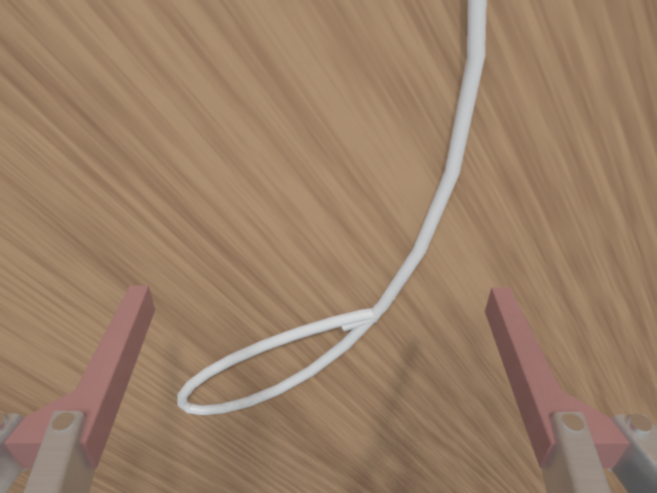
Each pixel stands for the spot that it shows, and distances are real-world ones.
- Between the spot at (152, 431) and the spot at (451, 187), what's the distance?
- Somewhere around 8.6 in.
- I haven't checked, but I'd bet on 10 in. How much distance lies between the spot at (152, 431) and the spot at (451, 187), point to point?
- Just about 8.6 in.
